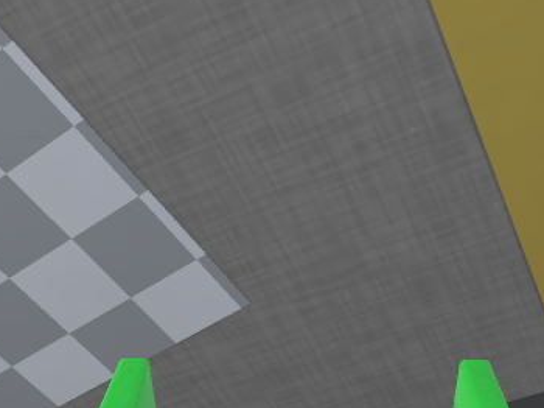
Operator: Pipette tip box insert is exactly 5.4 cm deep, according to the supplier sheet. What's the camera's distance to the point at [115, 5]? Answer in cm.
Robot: The depth is 31.5cm.
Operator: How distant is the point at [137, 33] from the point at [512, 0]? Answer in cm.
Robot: Around 82.3cm.
